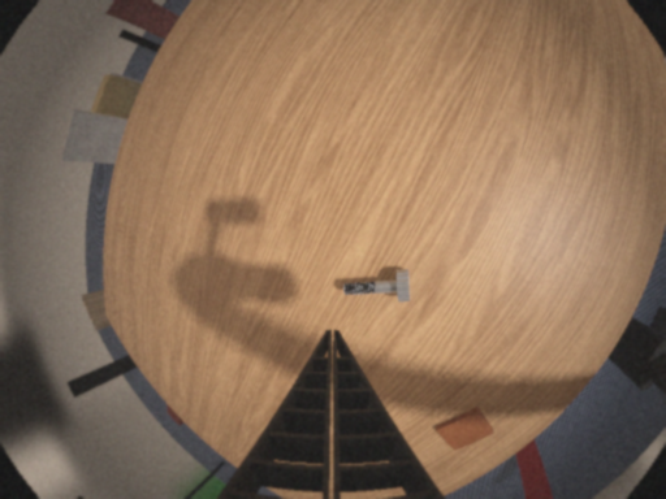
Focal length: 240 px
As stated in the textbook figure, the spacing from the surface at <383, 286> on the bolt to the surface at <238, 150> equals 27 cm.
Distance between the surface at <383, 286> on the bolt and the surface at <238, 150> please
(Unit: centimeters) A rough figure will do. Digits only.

27

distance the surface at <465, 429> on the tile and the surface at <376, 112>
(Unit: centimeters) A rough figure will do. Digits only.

43

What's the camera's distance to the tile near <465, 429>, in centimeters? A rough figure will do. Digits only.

23

